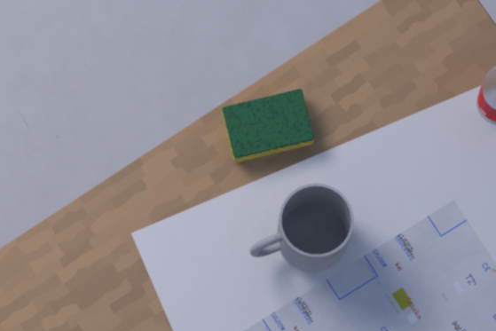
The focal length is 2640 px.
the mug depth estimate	3.03 meters
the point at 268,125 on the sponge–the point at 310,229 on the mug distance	0.13 meters
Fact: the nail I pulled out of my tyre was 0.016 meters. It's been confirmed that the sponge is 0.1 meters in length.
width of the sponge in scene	0.07 meters
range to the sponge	3.17 meters
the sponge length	0.1 meters
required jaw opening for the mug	0.09 meters
